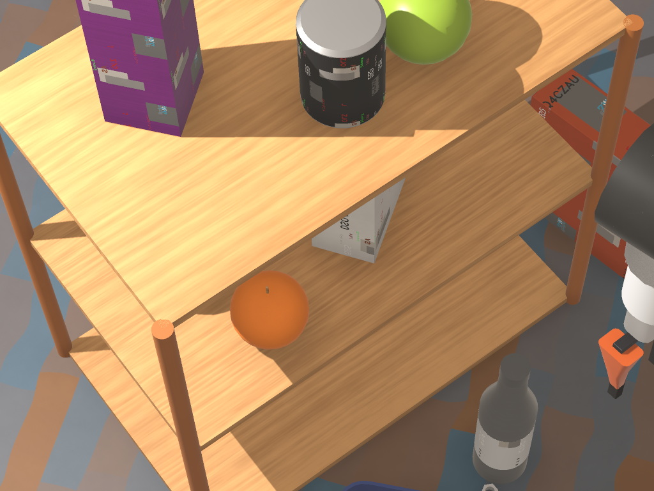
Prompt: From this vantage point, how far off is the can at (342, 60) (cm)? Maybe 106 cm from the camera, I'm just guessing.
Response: 136

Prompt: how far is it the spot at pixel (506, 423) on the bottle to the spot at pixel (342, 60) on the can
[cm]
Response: 51

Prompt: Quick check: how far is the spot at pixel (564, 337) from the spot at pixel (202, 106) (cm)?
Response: 64

